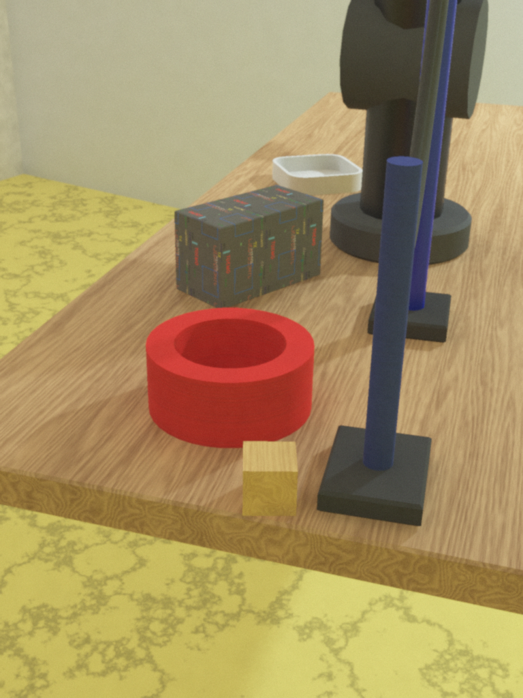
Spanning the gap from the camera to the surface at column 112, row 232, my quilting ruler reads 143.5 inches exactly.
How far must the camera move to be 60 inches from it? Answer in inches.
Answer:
83.5 inches.
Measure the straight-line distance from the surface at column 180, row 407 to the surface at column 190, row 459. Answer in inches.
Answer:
1.3 inches.
